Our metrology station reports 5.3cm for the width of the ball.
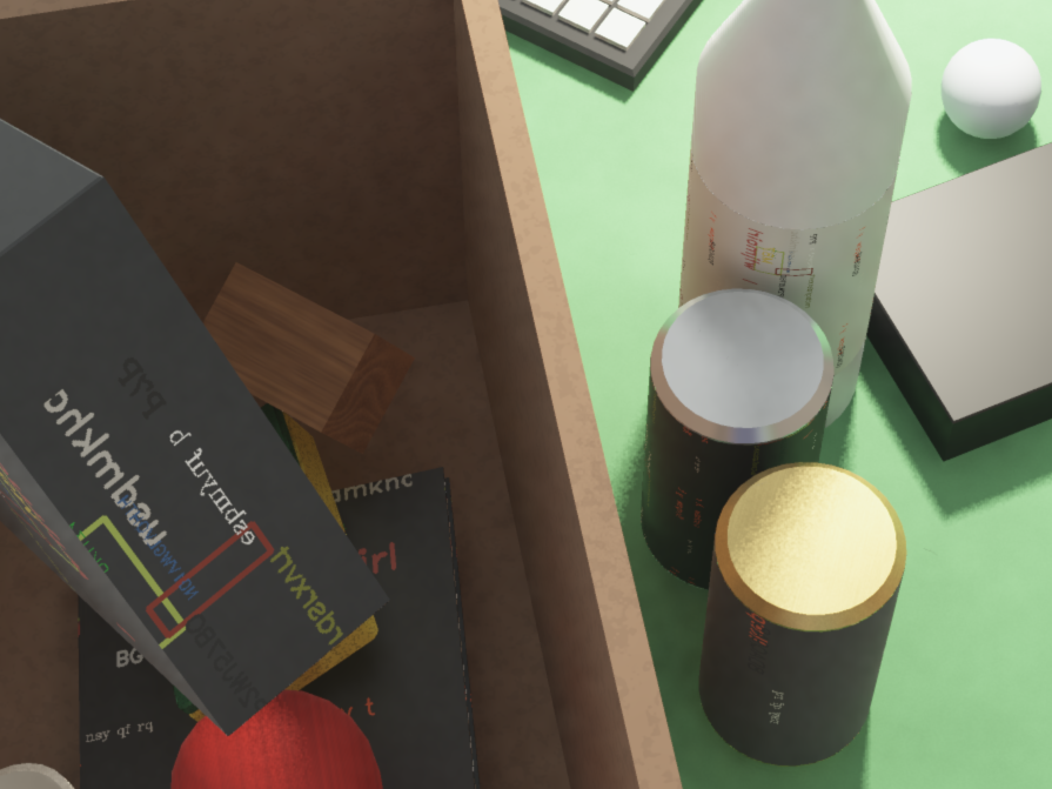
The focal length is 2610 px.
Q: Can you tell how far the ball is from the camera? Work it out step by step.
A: Physical size = 5.3 cm (from the question)
Opposite edges: (955, 124), (1027, 53)
Apparent size = √((1027 - 955)² + (124 - 53)²) = 101 px
Depth = focal length · physical size / apparent size = 2610 · 5.3 / 101 = 137.0 cm
